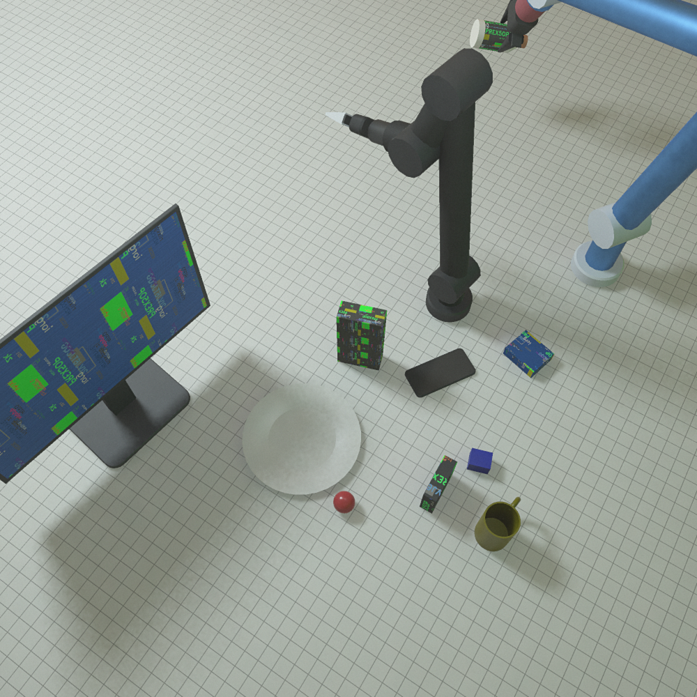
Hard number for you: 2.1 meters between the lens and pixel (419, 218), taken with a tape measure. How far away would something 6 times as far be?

Going by the figure you gave, it's 12.6 meters.

